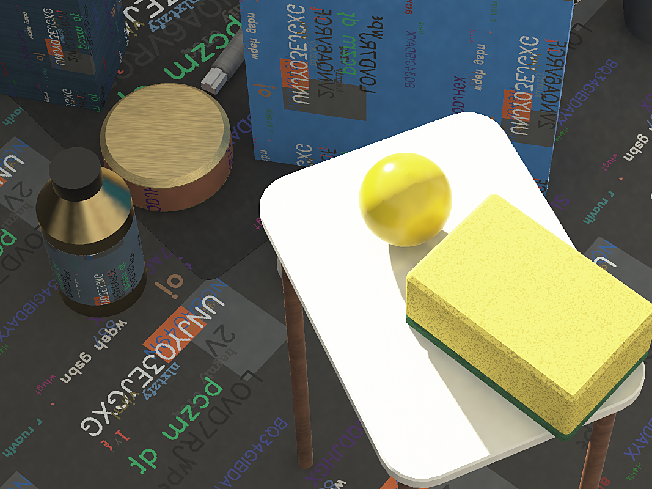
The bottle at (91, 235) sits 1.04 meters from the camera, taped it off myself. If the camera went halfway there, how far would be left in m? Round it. 0.52
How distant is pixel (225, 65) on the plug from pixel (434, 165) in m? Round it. 0.43
